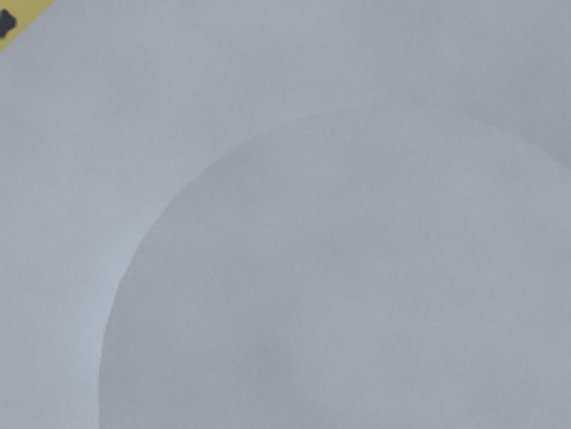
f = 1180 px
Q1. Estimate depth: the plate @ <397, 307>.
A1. 28.4 cm

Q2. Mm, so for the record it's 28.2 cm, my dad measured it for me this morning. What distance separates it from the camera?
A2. 28.2 cm

